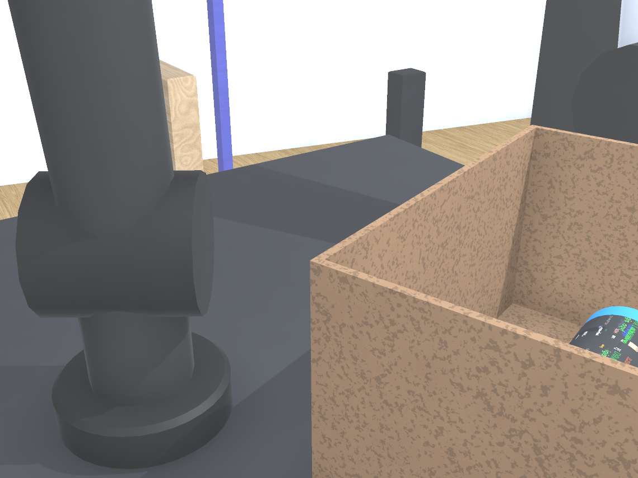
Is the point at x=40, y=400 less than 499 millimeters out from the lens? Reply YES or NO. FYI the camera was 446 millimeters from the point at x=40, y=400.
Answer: YES
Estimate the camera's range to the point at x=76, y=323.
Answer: 525 millimeters
